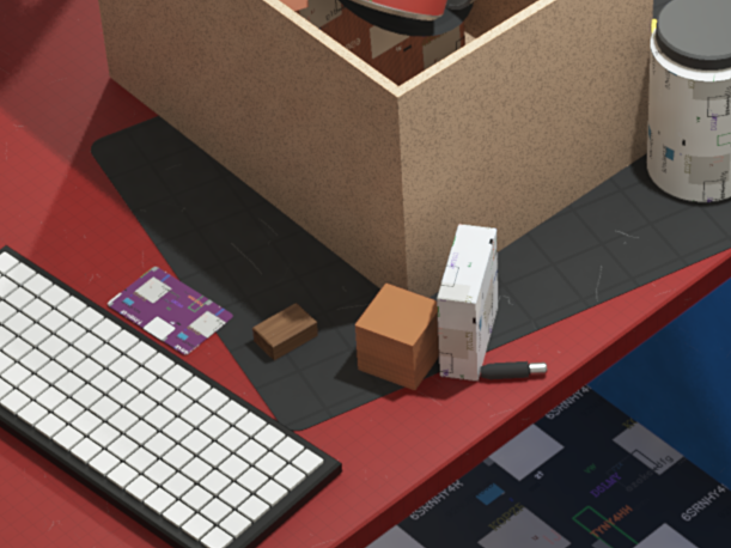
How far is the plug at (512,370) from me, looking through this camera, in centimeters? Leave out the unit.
213

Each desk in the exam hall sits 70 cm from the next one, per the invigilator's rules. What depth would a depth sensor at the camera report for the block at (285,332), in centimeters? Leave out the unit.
216

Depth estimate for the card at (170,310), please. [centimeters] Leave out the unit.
220

